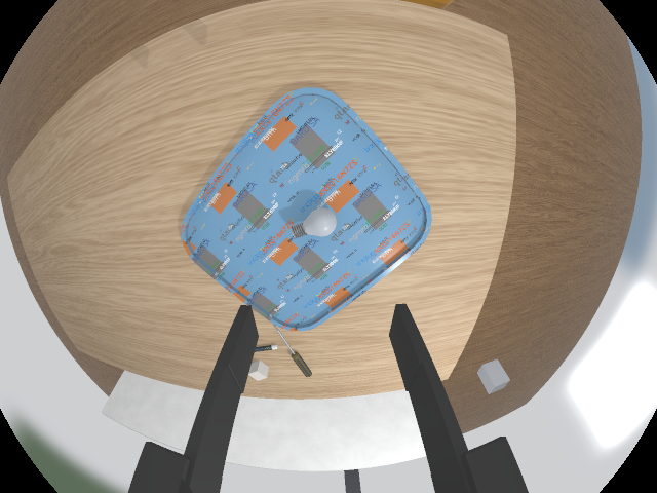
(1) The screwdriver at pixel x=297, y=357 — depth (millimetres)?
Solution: I'd say 384 mm.
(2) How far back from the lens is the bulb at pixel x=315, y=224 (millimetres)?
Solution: Maybe 256 mm.
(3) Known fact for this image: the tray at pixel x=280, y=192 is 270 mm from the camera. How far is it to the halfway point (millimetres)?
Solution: It works out to 135 mm.
